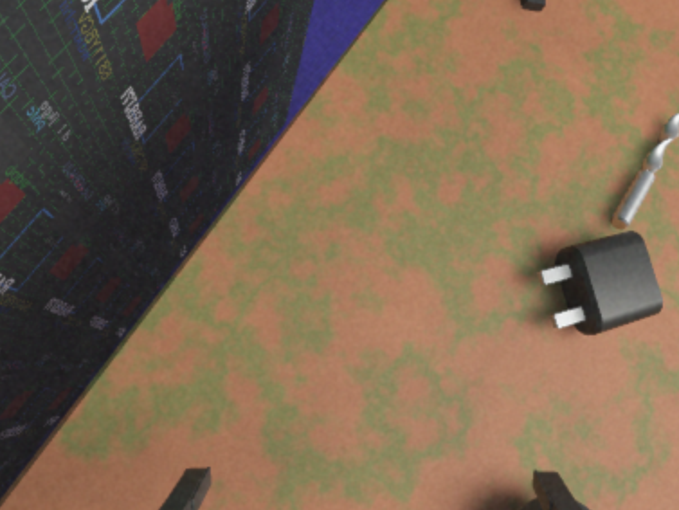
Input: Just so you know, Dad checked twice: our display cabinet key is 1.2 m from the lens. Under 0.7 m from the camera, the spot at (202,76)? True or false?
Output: True.
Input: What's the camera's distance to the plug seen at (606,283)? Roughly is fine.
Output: The plug seen at (606,283) sits about 0.24 m away.
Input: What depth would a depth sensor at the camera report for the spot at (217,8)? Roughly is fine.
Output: Around 0.46 m.
